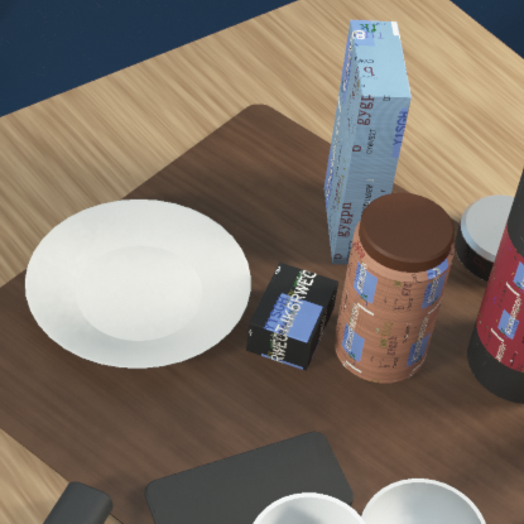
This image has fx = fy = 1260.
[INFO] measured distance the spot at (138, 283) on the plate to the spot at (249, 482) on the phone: 8 inches.
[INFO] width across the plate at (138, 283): 7 inches.
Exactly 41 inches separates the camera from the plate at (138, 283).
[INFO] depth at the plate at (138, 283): 41 inches.
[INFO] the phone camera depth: 36 inches.
